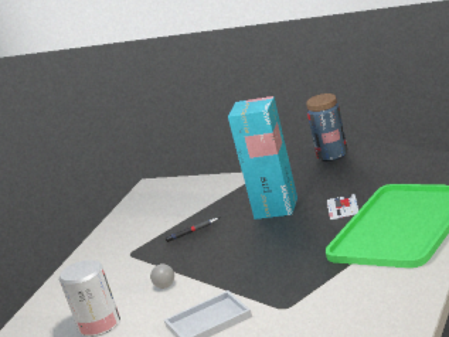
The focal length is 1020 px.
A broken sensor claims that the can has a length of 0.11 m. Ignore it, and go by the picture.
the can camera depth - 1.66 m.
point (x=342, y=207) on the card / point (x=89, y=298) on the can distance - 0.52 m.
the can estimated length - 0.12 m.
